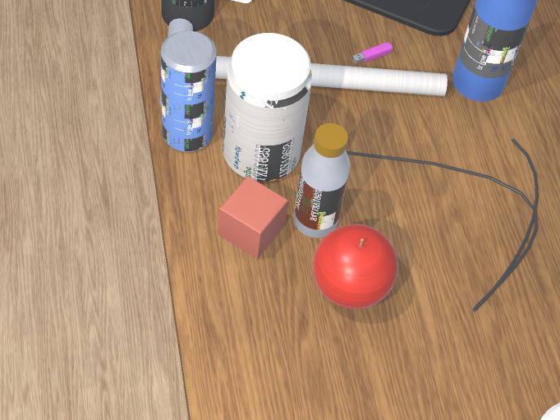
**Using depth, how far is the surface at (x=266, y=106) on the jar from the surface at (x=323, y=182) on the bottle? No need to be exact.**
0.09 m or so.

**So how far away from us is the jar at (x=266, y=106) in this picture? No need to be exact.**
Roughly 1.02 m from the viewpoint.

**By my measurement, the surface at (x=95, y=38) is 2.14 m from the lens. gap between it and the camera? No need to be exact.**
2.14 m.

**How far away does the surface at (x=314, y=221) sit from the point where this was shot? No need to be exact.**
Depth: 1.09 m.

